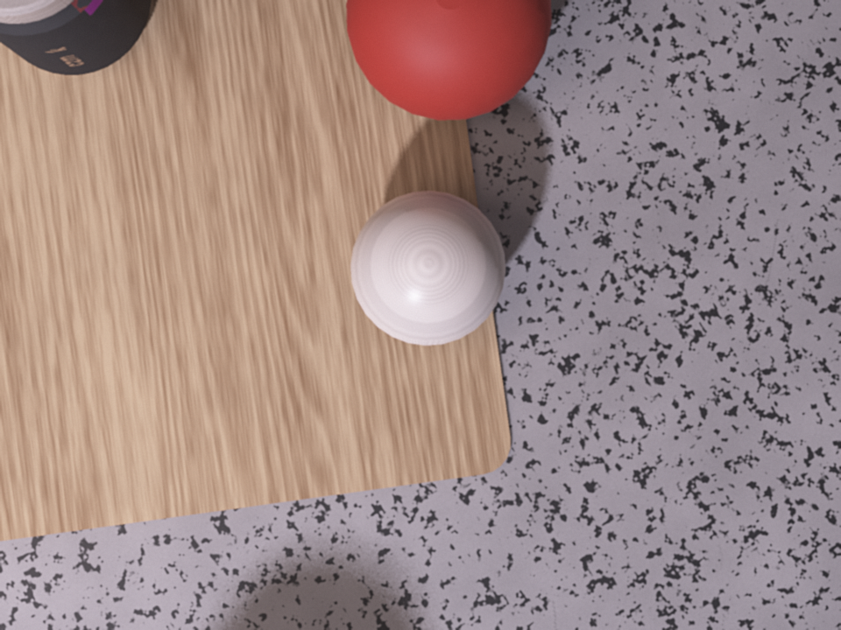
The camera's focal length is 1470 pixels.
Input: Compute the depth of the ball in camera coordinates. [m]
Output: 0.512
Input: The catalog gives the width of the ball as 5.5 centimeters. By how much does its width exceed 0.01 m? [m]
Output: 0.045
